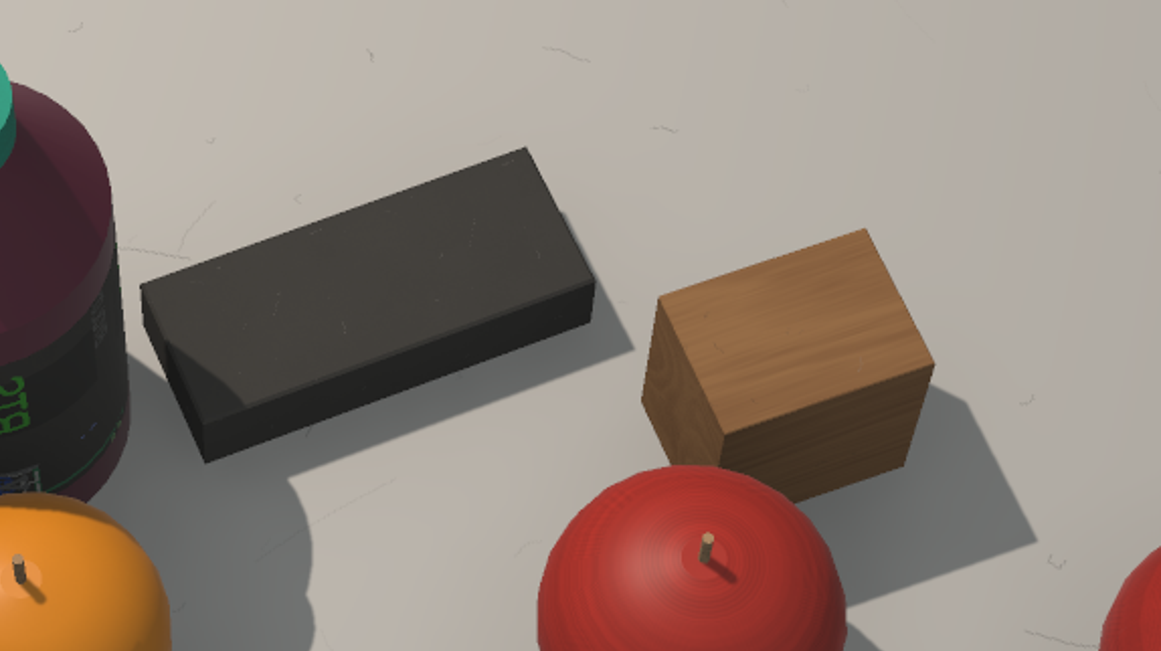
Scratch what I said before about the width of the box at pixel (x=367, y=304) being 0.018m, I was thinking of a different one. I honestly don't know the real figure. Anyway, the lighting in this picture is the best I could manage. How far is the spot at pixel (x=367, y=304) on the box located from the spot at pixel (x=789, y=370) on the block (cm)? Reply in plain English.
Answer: The distance is about 10.6 cm.
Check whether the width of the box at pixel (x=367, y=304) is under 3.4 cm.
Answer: no
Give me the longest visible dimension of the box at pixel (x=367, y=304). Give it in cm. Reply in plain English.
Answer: 10.4 cm end to end.
